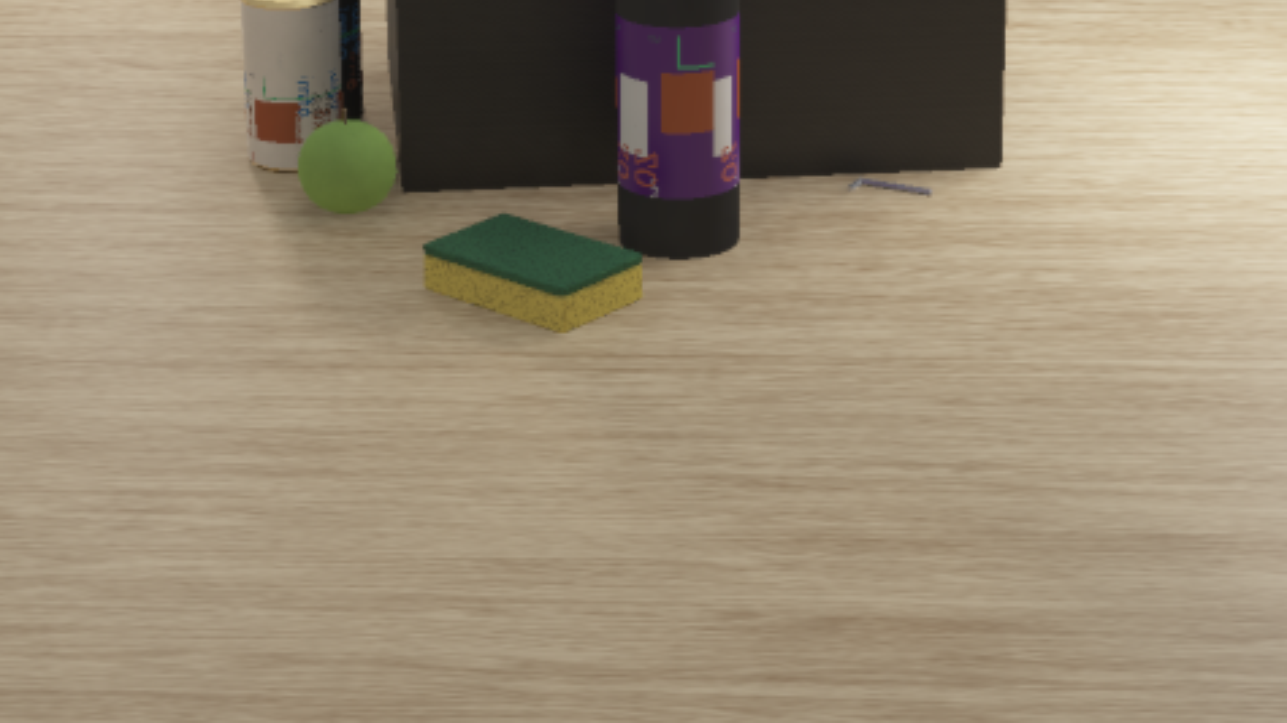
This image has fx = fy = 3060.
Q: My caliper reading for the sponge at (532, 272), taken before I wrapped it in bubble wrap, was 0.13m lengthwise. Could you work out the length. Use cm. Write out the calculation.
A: Real span ~ 13.0 cm (given)
There's nothing to calculate: the length is 13.0 cm.
